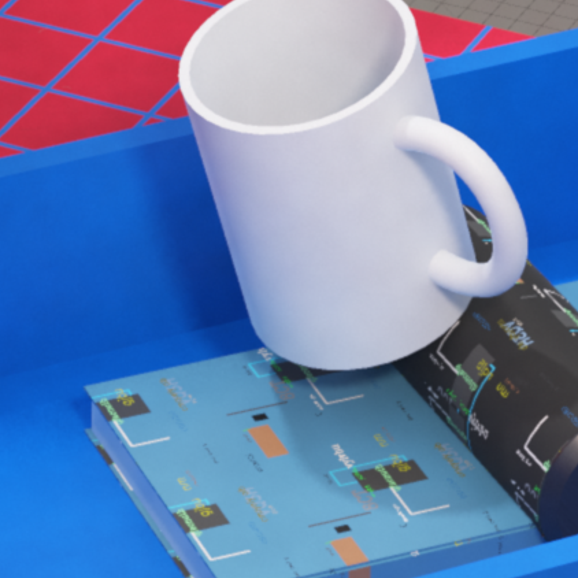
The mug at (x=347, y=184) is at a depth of 1.44 meters.
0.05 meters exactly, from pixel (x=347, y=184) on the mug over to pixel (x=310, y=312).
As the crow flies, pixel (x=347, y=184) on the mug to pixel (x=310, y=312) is 0.05 meters.
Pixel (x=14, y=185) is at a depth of 1.47 meters.
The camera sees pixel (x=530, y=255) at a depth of 1.57 meters.
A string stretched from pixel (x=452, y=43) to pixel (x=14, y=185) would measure 0.26 meters.
